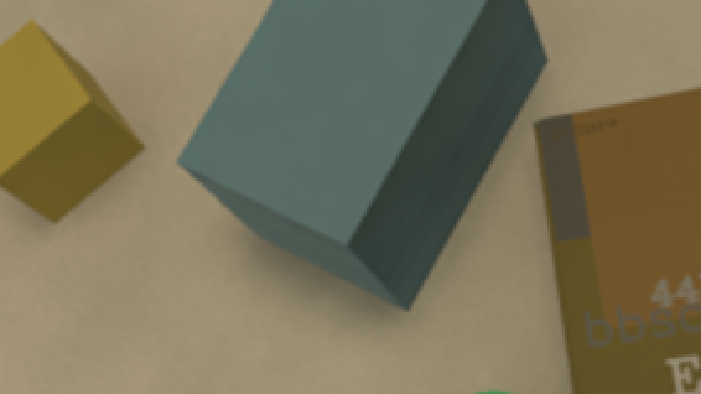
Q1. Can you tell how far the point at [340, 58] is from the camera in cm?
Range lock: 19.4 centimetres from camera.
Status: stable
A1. 19.4 centimetres

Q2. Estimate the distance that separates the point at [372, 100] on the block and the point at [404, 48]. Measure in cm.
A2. 0.9 centimetres

